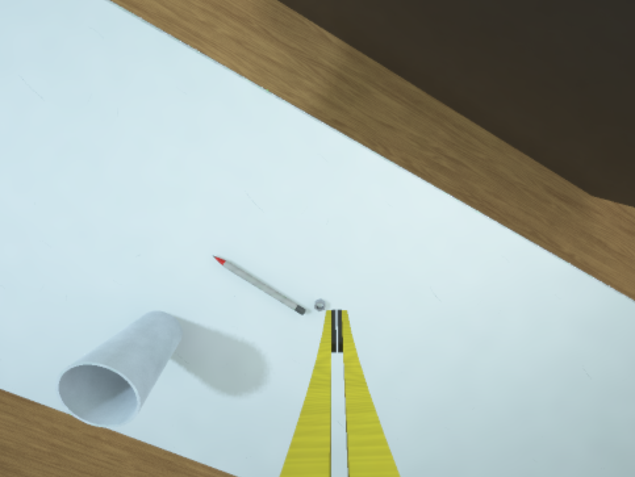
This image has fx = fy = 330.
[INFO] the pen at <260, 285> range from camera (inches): 15.5
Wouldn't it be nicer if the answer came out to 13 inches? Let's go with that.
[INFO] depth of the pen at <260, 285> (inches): 15.5
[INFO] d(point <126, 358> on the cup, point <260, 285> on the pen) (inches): 5.7
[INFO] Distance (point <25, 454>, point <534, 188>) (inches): 88
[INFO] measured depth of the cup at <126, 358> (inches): 13.2
